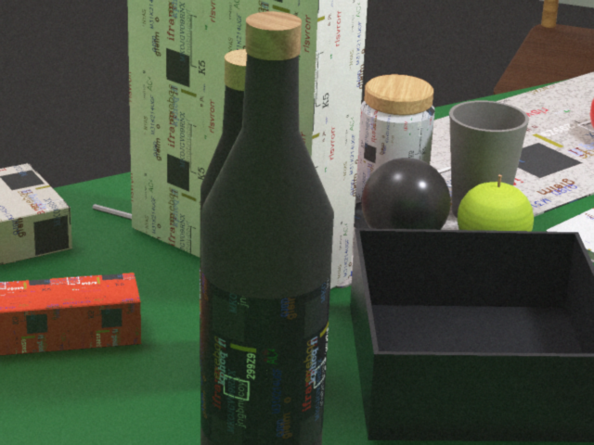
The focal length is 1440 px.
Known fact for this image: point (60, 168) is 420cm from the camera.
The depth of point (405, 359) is 119.7cm.
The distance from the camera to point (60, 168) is 420cm.
